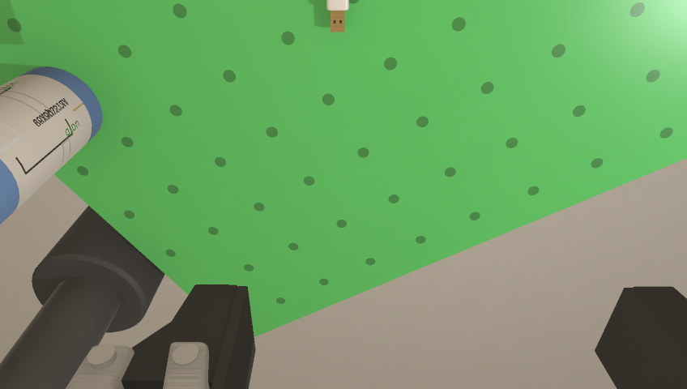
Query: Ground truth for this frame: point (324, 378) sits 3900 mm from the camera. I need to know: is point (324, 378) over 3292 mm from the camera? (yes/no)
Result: yes
